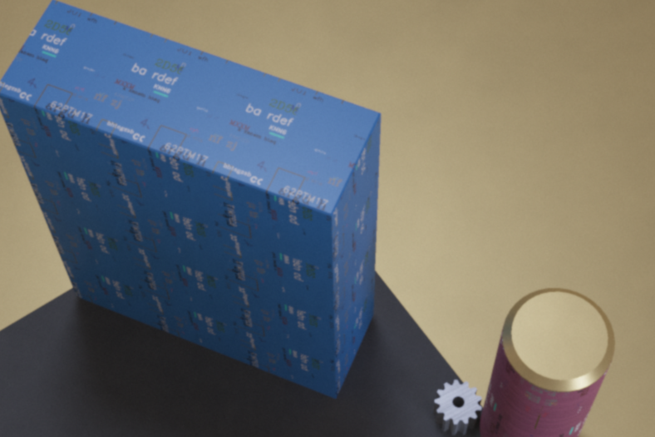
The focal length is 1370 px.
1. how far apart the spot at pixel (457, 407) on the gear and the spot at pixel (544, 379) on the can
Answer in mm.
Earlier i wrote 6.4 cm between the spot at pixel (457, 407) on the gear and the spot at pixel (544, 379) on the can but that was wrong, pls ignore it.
around 140 mm
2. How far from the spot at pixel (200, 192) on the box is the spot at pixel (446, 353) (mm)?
around 229 mm
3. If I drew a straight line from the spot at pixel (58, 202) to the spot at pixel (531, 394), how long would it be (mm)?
around 254 mm
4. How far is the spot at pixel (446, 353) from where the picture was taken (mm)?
around 784 mm
